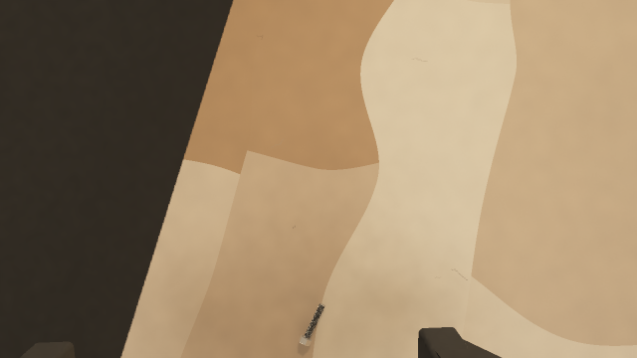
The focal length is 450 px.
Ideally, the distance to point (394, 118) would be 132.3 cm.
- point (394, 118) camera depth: 21 cm
